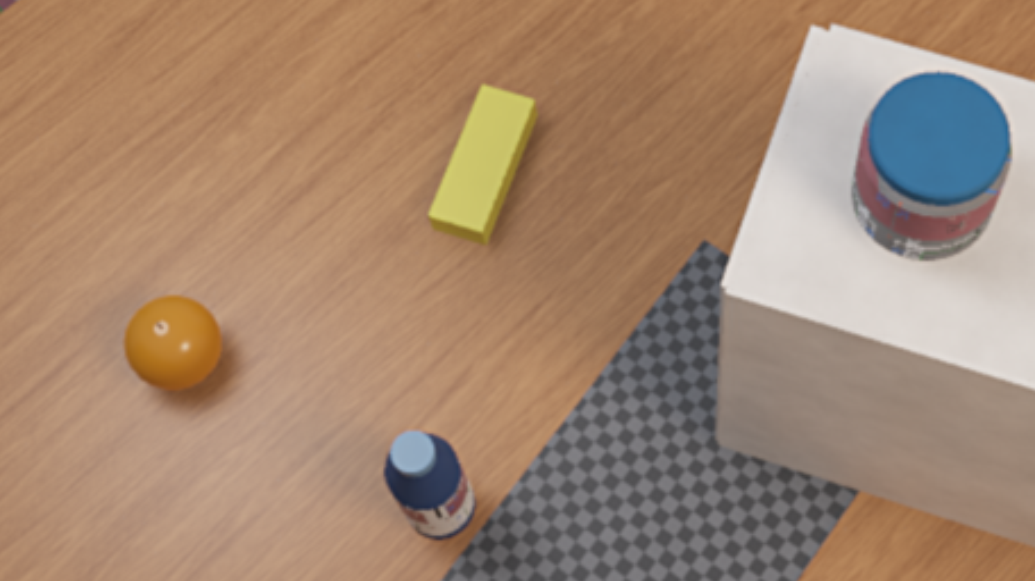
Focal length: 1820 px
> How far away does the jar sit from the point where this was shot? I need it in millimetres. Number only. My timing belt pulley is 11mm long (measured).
1050
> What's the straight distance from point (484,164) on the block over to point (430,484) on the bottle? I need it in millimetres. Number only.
310
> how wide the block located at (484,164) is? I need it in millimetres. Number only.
51
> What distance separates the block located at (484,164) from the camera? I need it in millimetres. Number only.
1503
